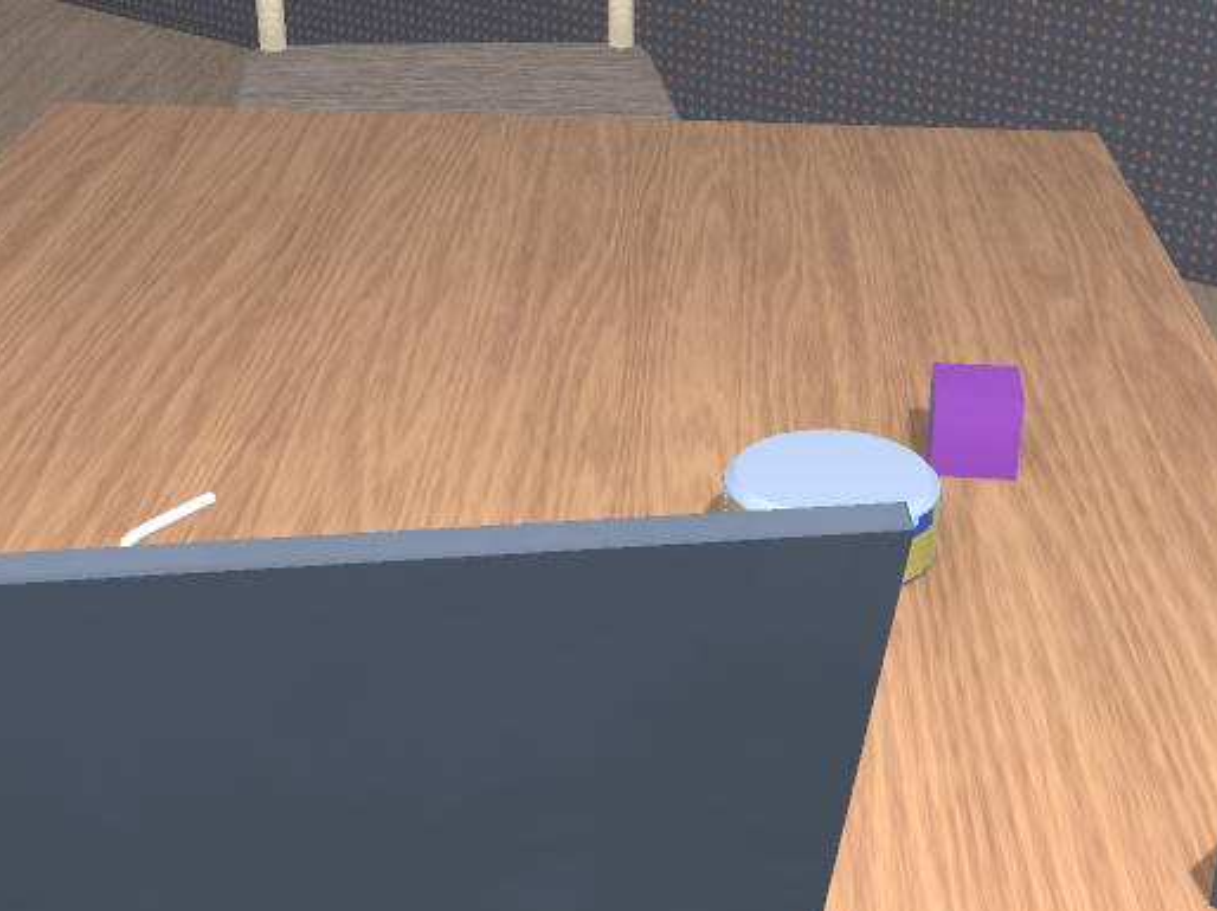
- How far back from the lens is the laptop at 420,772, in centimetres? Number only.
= 45.1
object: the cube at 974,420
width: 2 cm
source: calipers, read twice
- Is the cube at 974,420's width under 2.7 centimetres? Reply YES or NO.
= YES.
